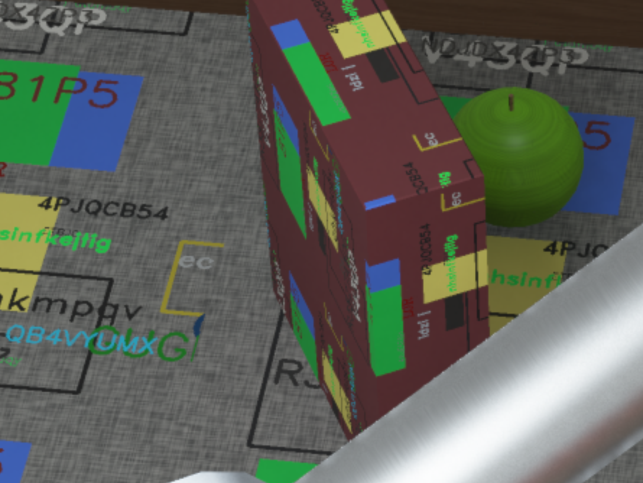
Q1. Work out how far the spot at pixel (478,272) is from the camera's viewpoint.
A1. About 1.79 metres.

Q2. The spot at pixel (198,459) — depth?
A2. About 1.92 metres.

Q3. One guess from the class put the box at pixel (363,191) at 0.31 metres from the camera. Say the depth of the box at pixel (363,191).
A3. About 1.74 metres.

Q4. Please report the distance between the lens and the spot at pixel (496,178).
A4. About 1.98 metres.

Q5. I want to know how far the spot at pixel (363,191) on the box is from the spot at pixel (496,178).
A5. About 0.25 metres.

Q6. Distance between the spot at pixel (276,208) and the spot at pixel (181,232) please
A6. About 0.12 metres.

